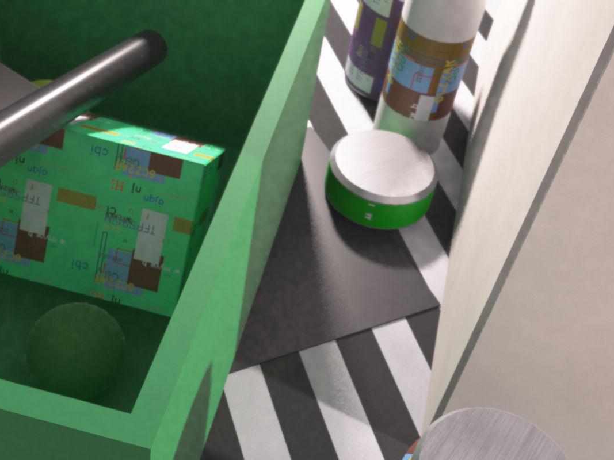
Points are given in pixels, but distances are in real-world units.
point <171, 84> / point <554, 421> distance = 37.6cm
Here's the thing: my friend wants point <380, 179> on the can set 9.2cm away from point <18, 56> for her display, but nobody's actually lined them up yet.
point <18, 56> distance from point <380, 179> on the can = 30.1cm
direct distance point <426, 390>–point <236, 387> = 12.4cm
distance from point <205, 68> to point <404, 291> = 22.3cm
